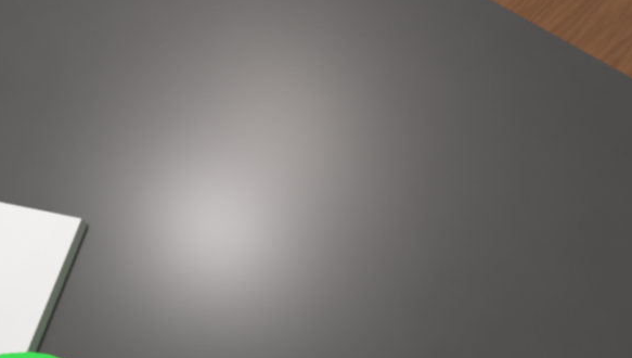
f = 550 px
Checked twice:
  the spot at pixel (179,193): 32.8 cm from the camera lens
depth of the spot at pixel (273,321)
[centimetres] 29.1 cm.
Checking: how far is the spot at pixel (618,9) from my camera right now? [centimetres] 161.7 cm.
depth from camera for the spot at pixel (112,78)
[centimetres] 36.9 cm.
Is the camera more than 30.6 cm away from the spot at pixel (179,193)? Yep.
